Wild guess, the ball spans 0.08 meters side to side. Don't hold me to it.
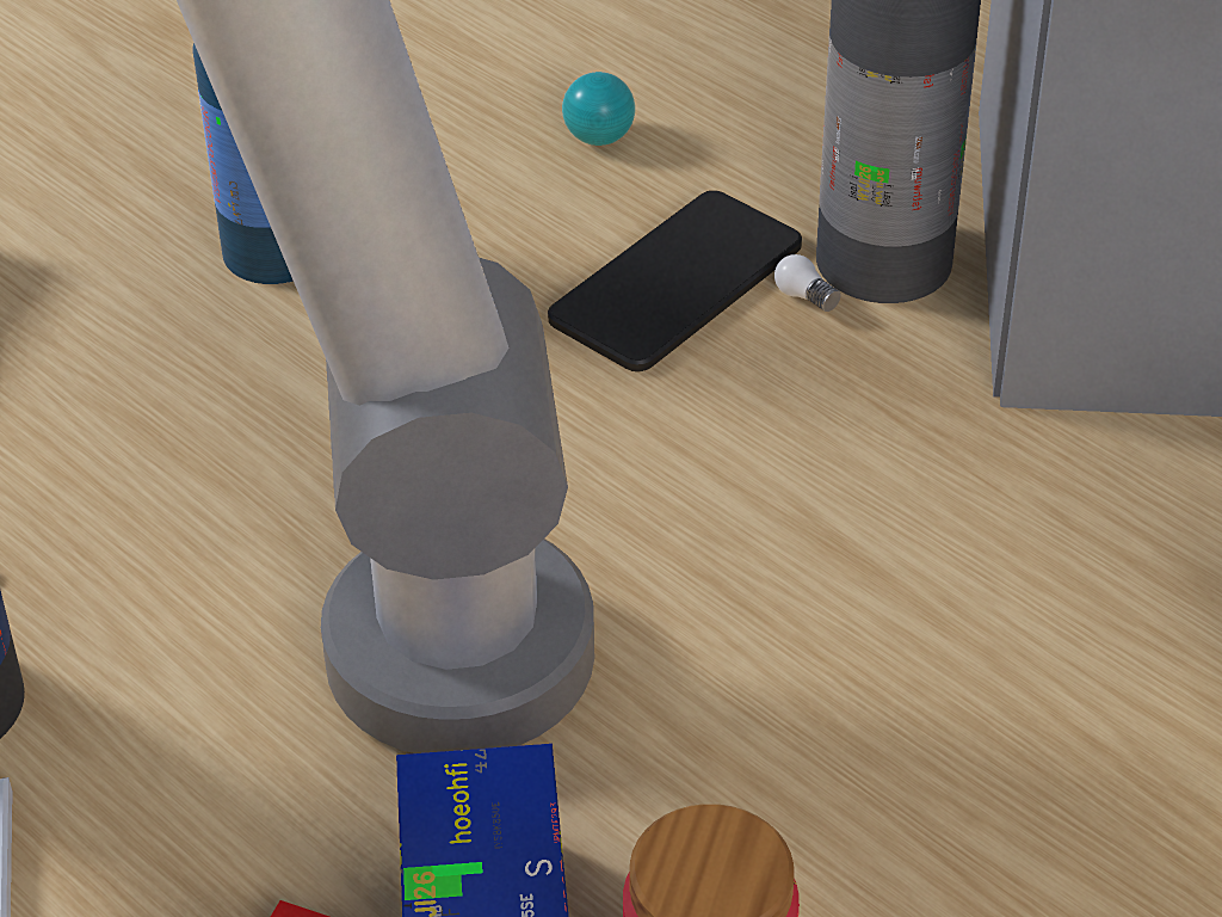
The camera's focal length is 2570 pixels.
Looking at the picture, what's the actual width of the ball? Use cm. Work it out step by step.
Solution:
Distance ≈ 148.7 cm
Edge pixels: (562, 108), (634, 108)
Size in the image = 634 - 562 = 72 px
Physical size = distance * size in the image / focal length = 148.7 * 72 / 2570 = 4.2 cm
